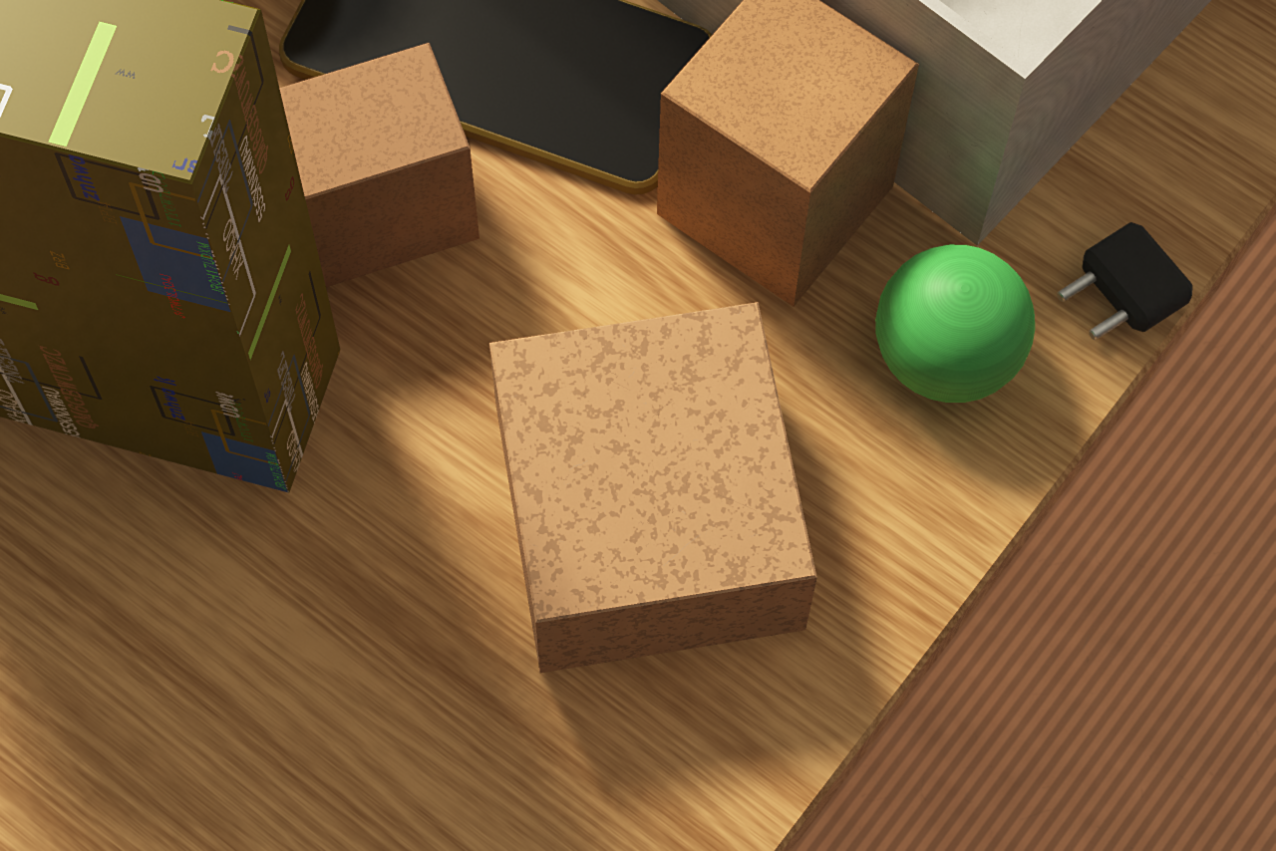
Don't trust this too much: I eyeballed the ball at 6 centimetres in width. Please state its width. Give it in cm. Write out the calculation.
Depth ≈ 88.9 cm
Opposite edges: (875, 323), (1034, 323)
Apparent size = 1034 − 875 = 159 px
Focal length ≈ 2520 px
True size = depth × apparent size ÷ focal length = 88.9 × 159 ÷ 2520 = 5.6 cm
